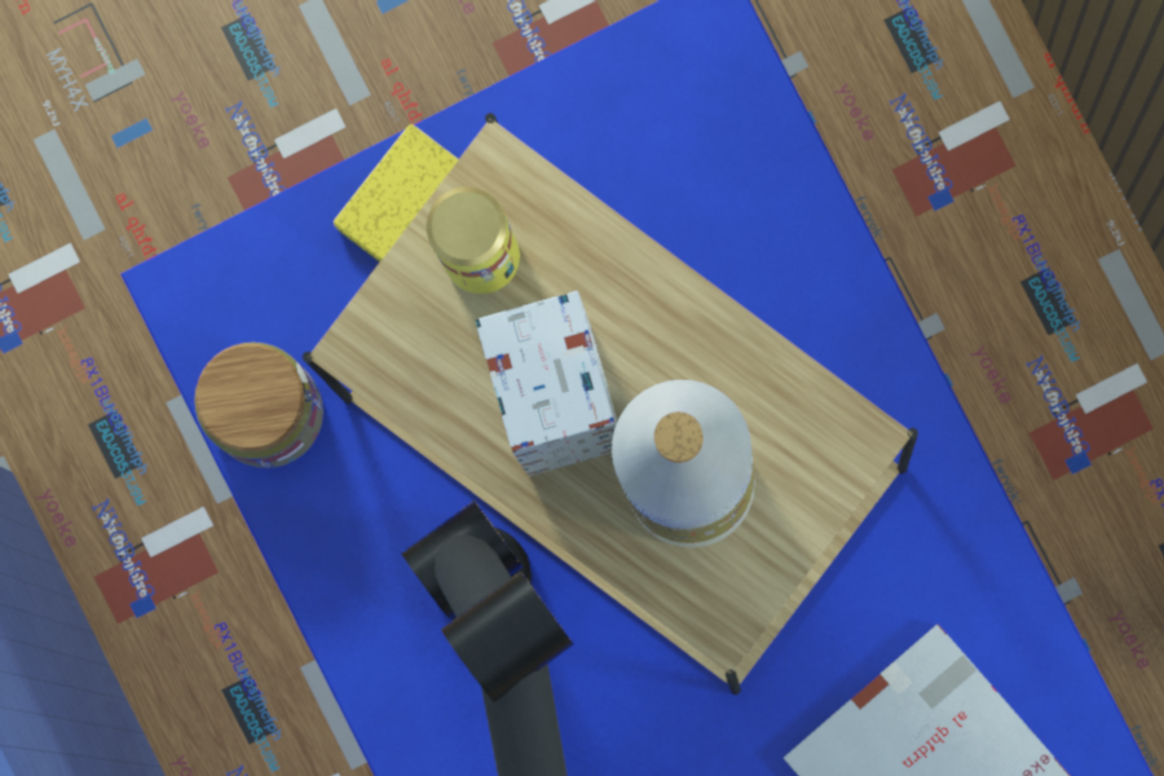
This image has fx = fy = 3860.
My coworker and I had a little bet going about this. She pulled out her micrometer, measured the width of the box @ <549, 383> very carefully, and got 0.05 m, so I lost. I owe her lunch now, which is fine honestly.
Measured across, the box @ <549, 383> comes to 0.05 m.
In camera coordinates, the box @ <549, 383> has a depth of 1.8 m.
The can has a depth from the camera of 1.82 m.
